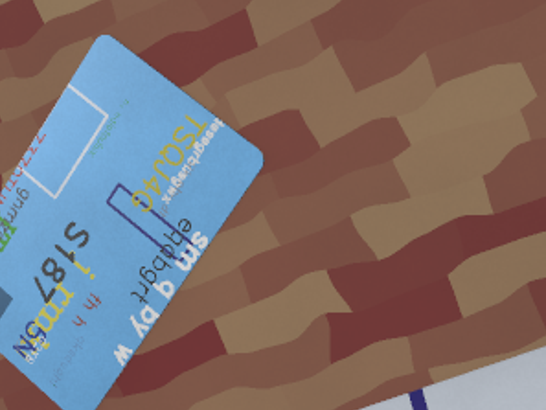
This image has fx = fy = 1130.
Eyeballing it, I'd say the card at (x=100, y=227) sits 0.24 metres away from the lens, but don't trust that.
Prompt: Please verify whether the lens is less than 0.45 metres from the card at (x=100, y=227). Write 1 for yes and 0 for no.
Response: 1

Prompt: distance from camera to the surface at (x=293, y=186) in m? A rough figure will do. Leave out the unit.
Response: 0.27

